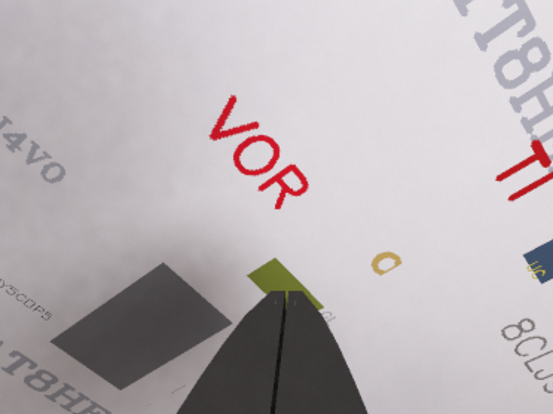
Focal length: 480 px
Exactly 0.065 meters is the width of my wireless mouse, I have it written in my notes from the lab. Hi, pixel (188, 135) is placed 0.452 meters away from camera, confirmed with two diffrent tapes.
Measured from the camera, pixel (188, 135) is 0.452 meters away.
